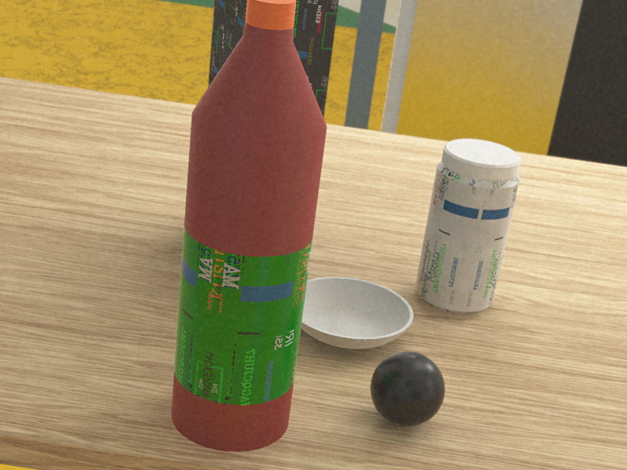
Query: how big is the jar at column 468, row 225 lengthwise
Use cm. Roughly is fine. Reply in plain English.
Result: I'd say 16 centimetres.
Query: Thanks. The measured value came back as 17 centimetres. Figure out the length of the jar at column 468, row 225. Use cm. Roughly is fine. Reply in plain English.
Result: I'll go with the given 17 centimetres.
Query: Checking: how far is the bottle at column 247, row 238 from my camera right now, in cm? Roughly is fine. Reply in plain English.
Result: 70 centimetres.
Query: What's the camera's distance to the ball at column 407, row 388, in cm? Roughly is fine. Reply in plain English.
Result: 81 centimetres from the camera.
